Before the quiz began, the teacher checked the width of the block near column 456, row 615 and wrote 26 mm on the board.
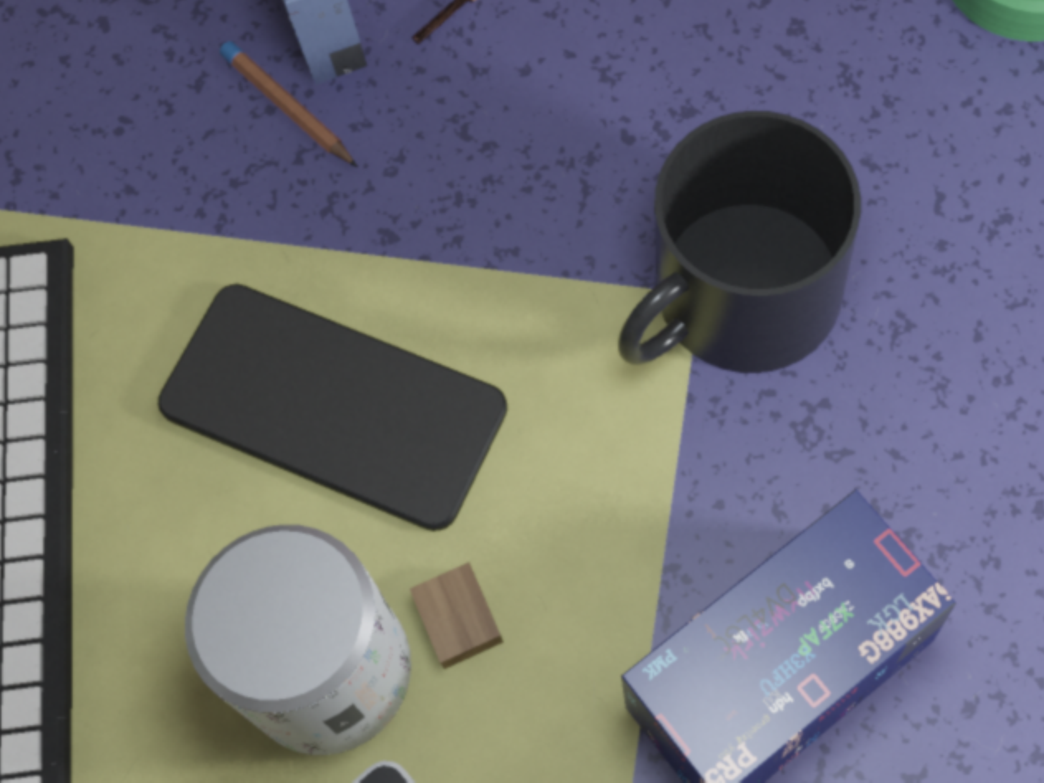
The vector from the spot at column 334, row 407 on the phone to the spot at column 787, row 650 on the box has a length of 232 mm.
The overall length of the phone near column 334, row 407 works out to 143 mm.
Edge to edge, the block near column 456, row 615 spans 26 mm.
